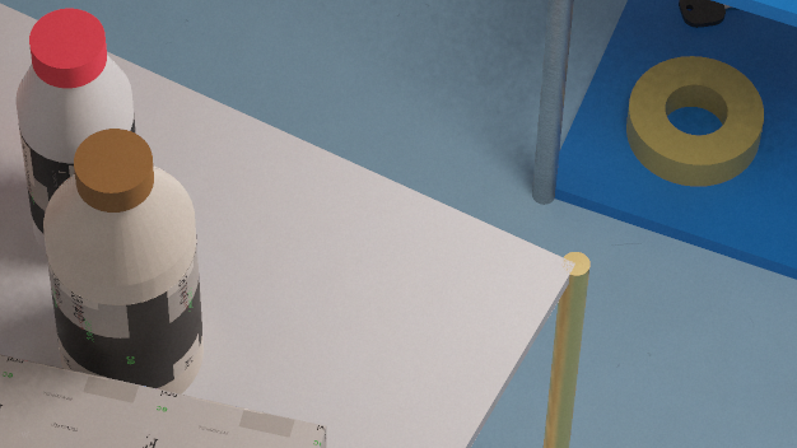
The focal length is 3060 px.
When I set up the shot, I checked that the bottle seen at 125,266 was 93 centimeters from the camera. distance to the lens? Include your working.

Depth ≈ 93.0 cm (your figure)
So the depth is 93.0 cm.
